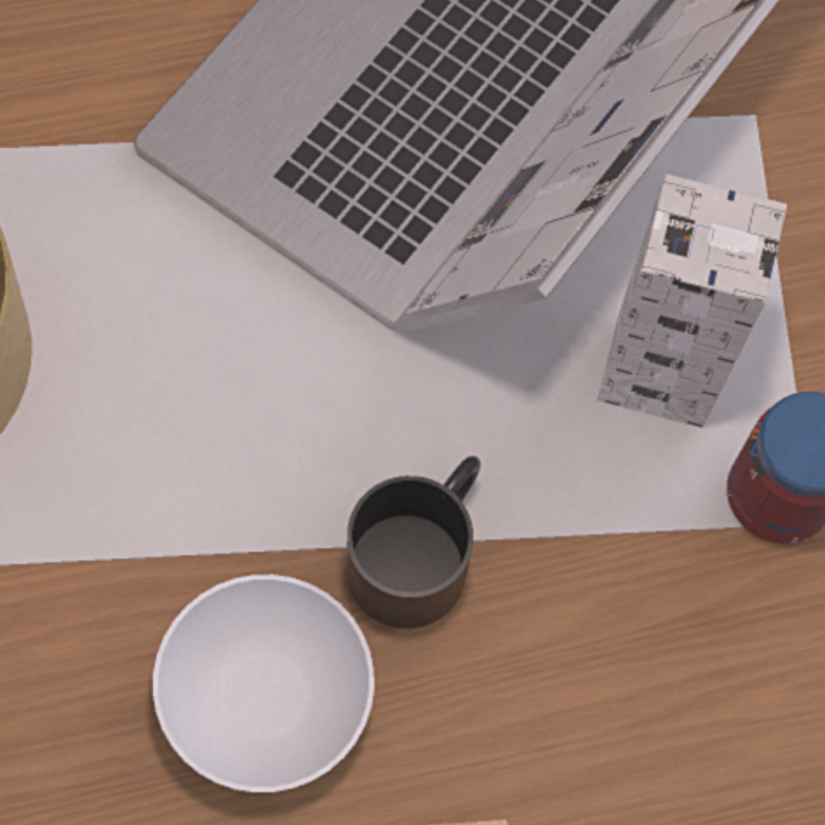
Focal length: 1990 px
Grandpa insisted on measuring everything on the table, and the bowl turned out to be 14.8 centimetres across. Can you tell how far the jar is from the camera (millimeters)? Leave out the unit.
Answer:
1323
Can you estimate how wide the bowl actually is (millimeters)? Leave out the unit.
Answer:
148
